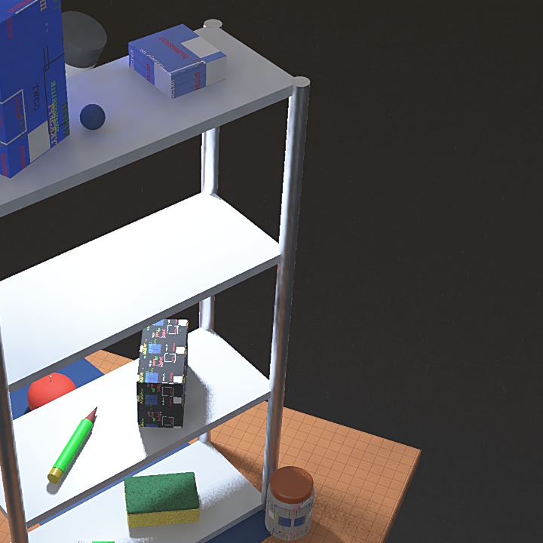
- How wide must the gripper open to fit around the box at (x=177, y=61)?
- 0.08 m
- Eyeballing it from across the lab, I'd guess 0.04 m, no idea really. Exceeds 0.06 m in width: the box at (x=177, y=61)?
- yes
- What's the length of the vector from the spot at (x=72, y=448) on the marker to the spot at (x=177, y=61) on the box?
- 0.5 m
